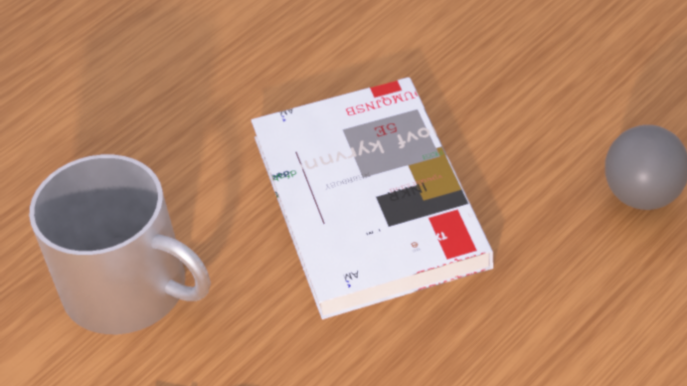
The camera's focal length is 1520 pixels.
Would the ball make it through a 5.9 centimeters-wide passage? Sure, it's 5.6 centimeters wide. yes
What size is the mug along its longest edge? ~11.6 centimeters
